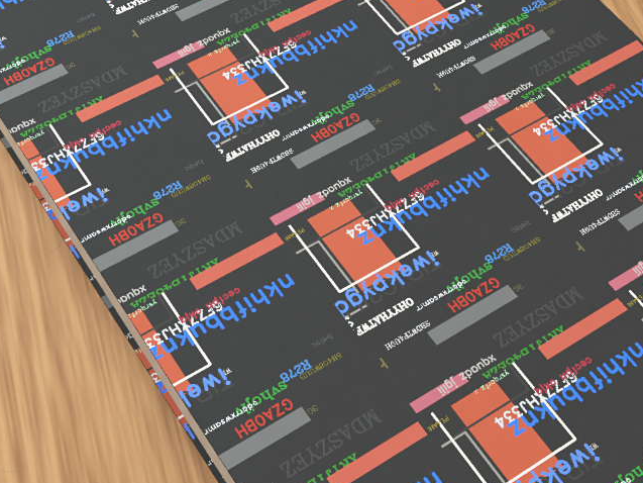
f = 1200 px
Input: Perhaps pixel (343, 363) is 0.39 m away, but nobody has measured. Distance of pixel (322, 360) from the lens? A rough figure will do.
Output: 0.29 m
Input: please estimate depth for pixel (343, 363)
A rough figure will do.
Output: 0.29 m
